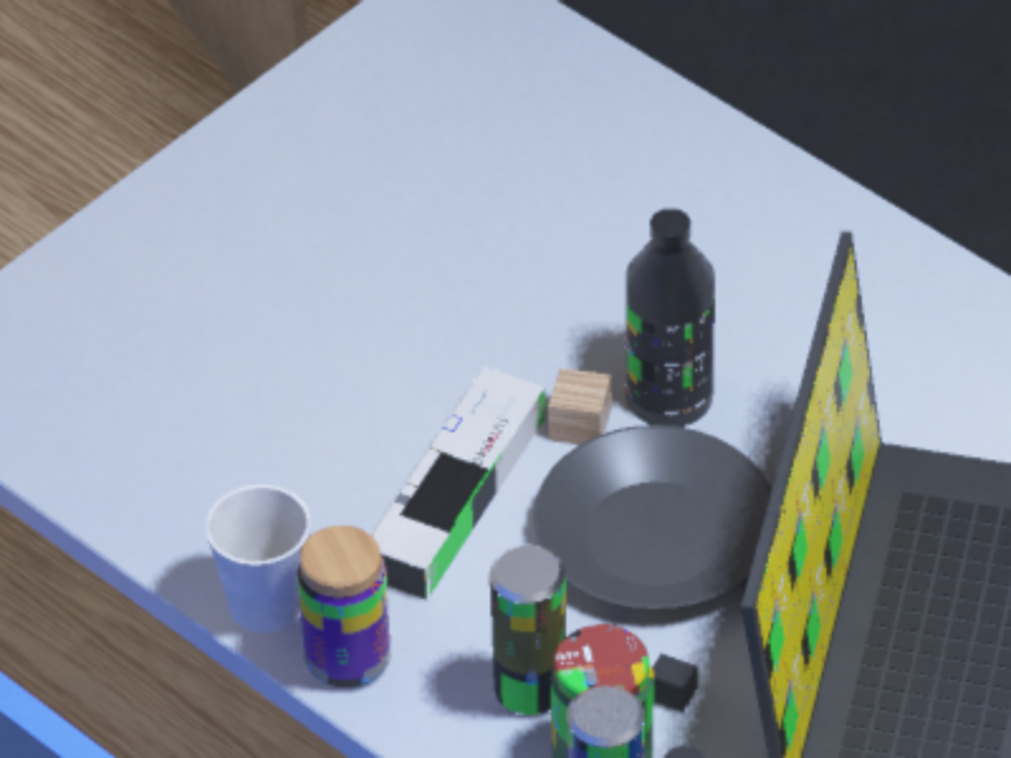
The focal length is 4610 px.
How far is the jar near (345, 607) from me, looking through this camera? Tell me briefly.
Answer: In camera coordinates, the jar near (345, 607) has a depth of 3.25 meters.
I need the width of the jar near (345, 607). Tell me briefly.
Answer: The width across the jar near (345, 607) works out to 0.06 meters.
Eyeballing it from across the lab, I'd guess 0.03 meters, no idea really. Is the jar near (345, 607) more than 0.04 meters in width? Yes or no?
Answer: yes
